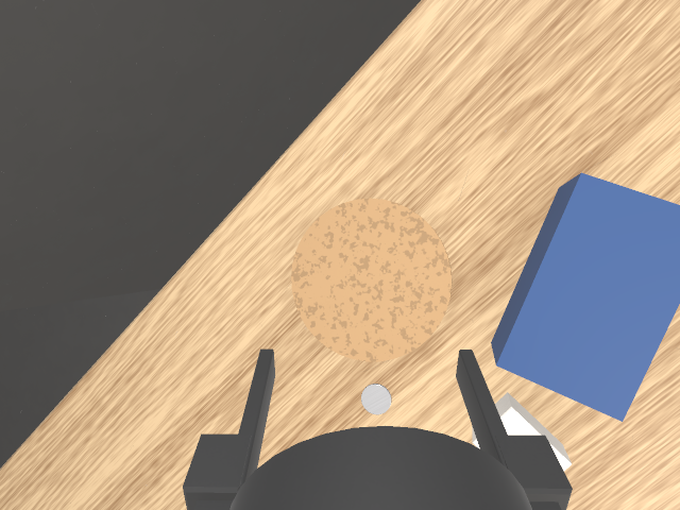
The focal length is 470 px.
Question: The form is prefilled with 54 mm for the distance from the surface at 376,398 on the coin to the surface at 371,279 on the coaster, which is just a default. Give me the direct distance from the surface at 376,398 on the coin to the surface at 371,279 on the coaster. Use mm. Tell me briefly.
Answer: ~71 mm

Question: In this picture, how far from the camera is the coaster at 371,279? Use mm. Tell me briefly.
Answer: The depth is 276 mm.

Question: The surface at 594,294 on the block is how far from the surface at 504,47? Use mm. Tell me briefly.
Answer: The distance is about 144 mm.

